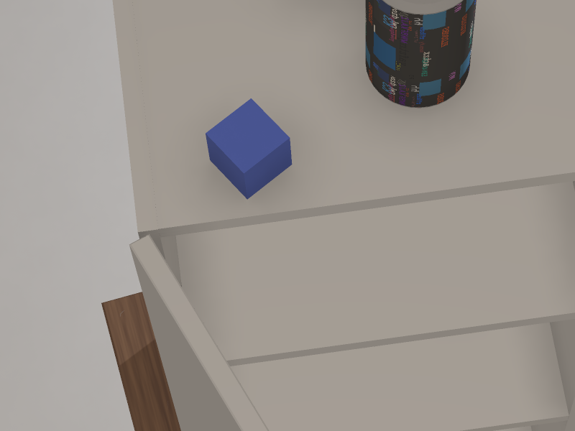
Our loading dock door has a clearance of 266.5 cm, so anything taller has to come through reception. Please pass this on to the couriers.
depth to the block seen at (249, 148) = 114.2 cm
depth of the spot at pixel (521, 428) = 185.1 cm
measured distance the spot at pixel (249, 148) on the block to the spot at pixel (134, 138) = 8.7 cm
